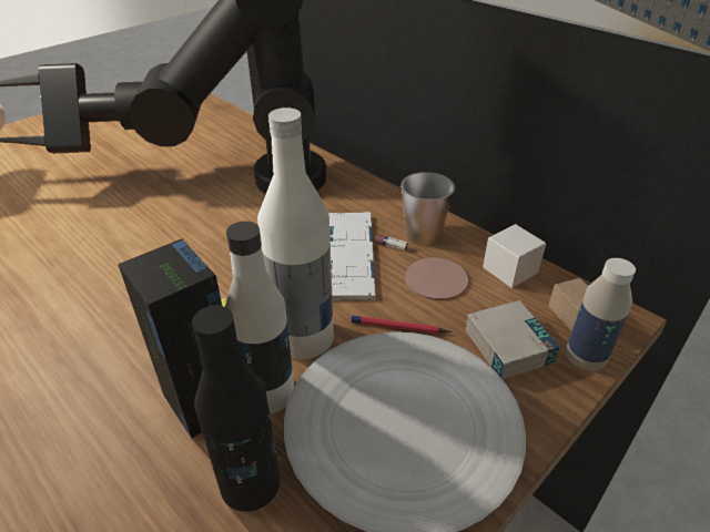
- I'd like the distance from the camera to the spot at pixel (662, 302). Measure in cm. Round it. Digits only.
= 100
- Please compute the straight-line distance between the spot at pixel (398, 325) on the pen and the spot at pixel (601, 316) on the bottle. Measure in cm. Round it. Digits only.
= 24
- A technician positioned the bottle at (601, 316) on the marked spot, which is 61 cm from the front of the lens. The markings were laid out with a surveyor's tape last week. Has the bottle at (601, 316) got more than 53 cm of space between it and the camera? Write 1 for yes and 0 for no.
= 1
